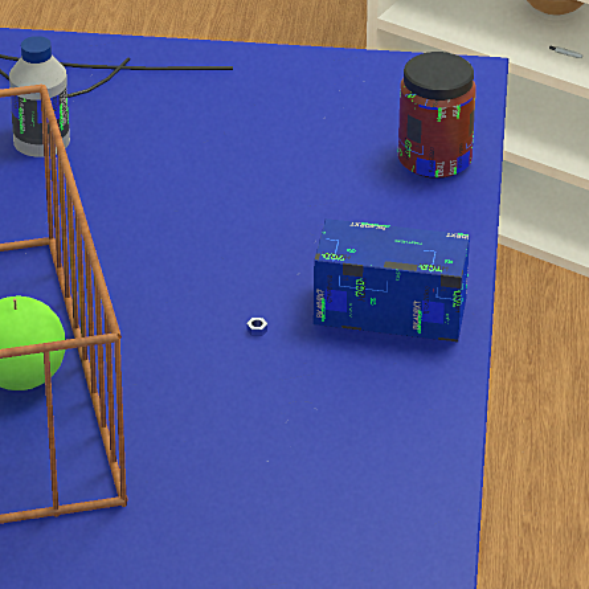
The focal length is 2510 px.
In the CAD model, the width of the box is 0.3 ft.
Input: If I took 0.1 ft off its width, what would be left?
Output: 0.2 ft
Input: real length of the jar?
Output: about 0.4 ft
